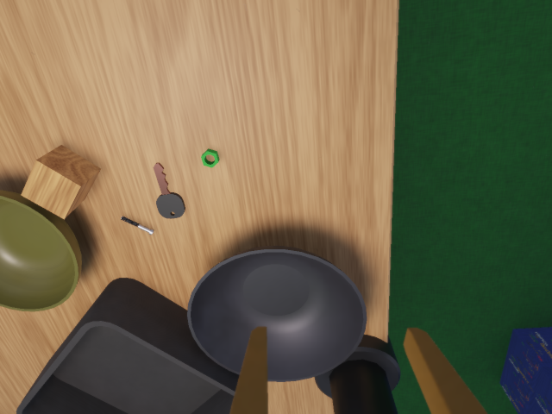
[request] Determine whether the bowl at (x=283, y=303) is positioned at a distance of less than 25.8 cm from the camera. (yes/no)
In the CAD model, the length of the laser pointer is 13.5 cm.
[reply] No
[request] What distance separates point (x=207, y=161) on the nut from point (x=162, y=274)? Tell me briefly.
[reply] It comes to 13.3 cm.
